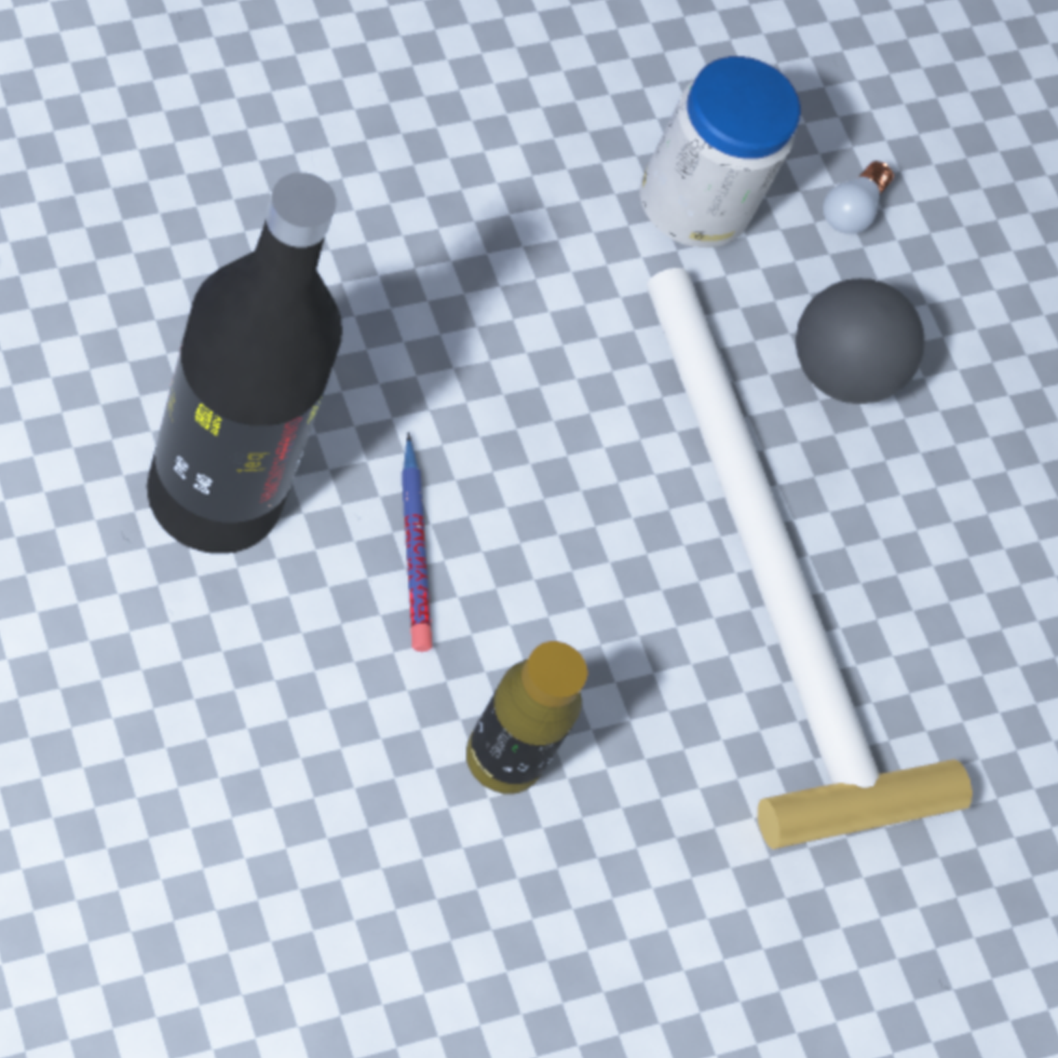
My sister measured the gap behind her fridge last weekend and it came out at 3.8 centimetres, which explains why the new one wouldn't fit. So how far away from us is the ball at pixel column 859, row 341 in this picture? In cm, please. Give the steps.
Real size: about 7.0 cm
Edge pixels: (796, 340), (924, 340)
Apparent size = 924 - 796 = 128 px
Focal length: about 2910 px
Depth = focal length * real size / apparent size = 2910 * 7.0 / 128 = 159.1 cm
